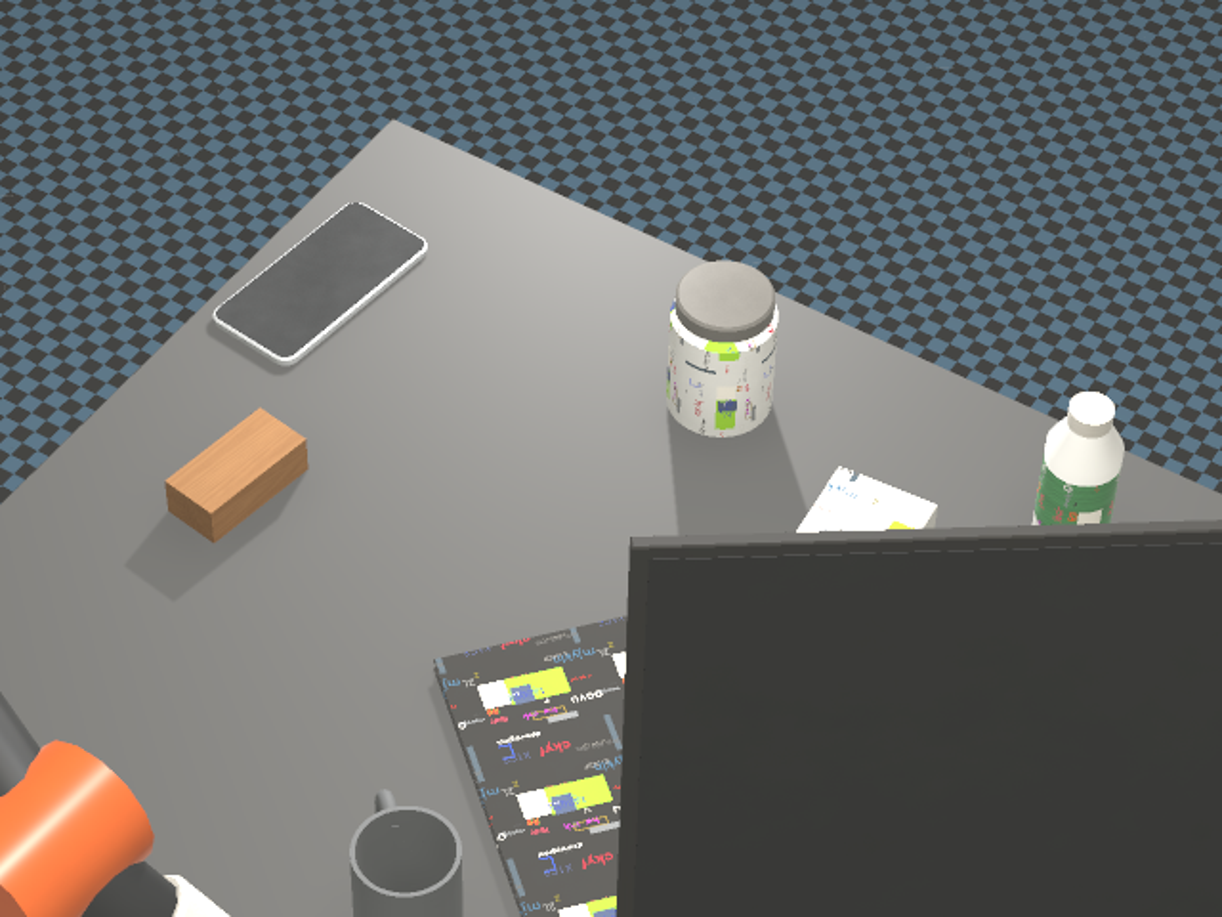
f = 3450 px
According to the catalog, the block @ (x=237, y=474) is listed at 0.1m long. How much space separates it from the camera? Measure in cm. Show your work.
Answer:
Physical size ≈ 10.0 cm (from the question)
Endpoints: (180, 519), (292, 430)
Size in pixels = √((292 - 180)² + (519 - 430)²) = 143 px
Depth = focal length × physical size / size in pixels = 3450 × 10.0 / 143 = 241.3 cm
